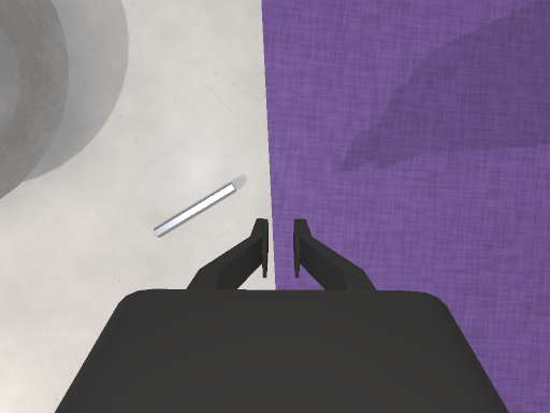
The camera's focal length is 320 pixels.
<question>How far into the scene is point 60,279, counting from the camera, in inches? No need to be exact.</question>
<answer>About 8 inches.</answer>
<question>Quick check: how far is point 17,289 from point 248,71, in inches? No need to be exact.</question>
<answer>approx 8 inches</answer>
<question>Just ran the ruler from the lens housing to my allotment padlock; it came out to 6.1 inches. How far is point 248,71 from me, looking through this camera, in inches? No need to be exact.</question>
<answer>The camera is 8 inches from point 248,71.</answer>
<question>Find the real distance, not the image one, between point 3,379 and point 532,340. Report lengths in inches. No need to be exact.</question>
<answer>About 14 inches, straight-line.</answer>
